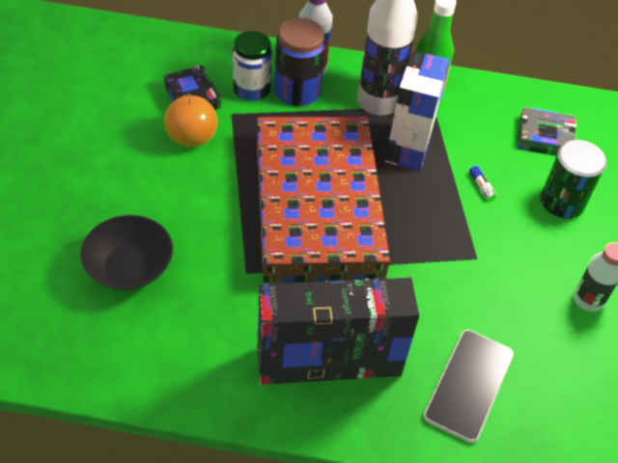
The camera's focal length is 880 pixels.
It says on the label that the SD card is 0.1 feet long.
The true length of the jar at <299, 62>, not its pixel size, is 0.5 feet.
